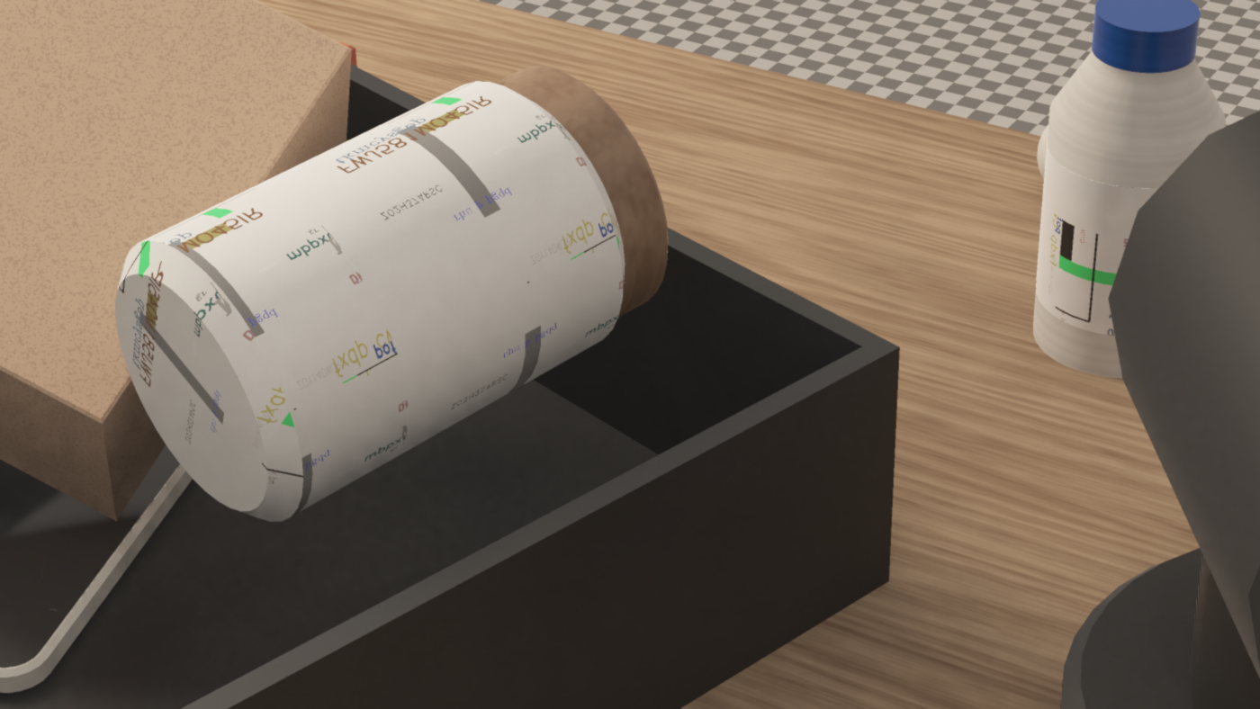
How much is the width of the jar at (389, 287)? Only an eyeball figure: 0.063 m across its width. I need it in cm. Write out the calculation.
Depth ≈ 64.5 cm
Endpoints: (329, 150), (463, 418)
Size in pixels = √((463 − 329)² + (418 − 150)²) = 300 px
Focal length ≈ 2600 px
Physical size = depth × size in pixels / focal length = 64.5 × 300 / 2600 = 7.4 cm
